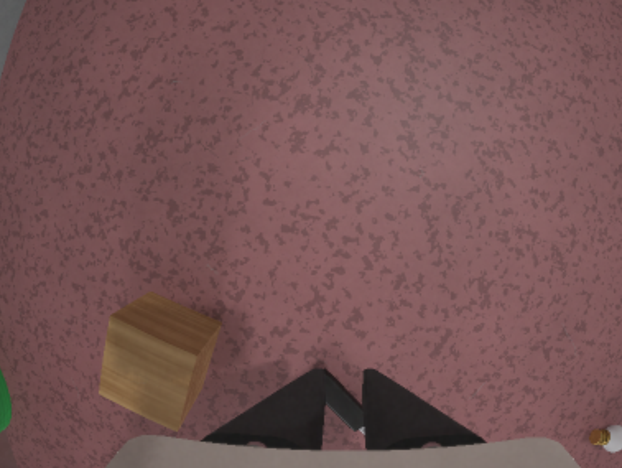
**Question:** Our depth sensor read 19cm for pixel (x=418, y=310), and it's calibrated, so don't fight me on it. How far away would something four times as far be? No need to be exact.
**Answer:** 76cm

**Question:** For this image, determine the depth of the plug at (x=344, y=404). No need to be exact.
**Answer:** about 19cm

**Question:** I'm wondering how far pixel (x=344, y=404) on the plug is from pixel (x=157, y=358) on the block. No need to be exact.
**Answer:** about 10cm

